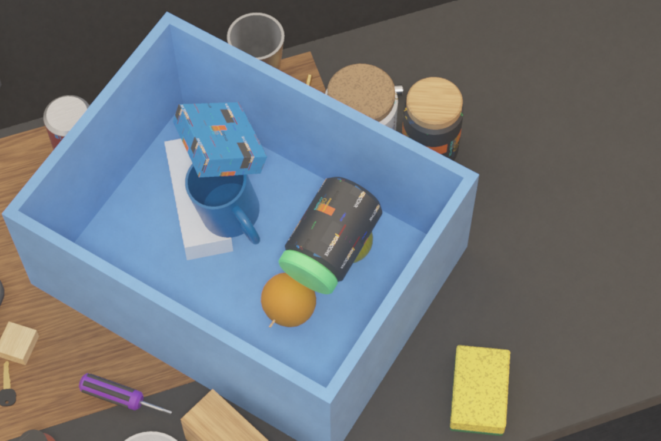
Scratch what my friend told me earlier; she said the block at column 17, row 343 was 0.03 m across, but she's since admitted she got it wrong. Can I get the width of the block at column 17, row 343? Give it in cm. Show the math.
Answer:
Depth ≈ 164.7 cm
Edge pixels: (2, 336), (32, 350)
Size in pixels = √((32 − 2)² + (350 − 336)²) = 33 px
Focal length ≈ 1500 px
Real size = depth × size in pixels ÷ focal length = 164.7 × 33 ÷ 1500 = 3.6 cm
